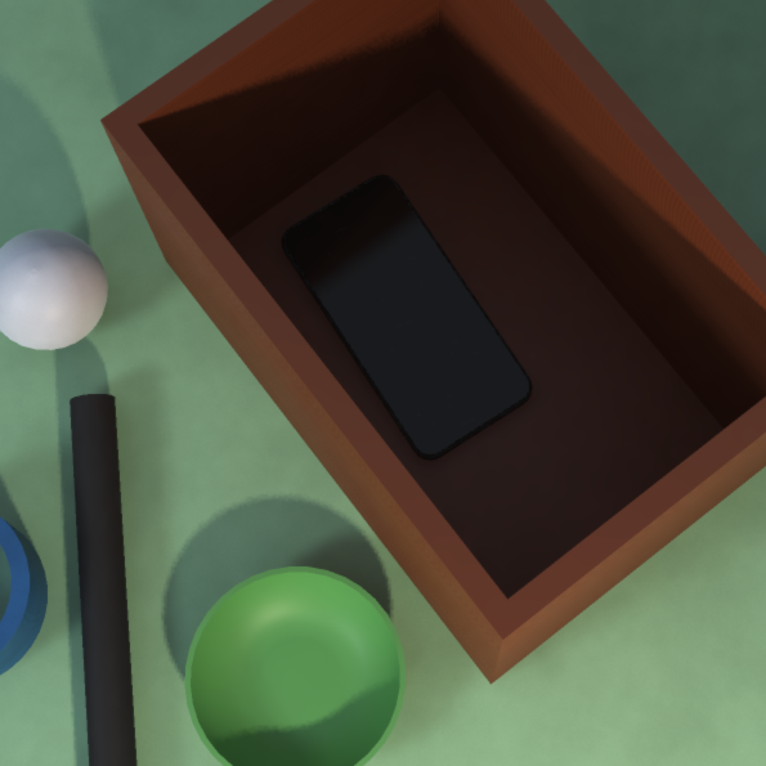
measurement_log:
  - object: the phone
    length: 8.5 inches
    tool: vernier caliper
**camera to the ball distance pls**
55.7 inches.

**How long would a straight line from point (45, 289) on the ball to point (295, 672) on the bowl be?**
13.2 inches.

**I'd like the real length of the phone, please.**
8.5 inches.

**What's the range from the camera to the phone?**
58.5 inches.

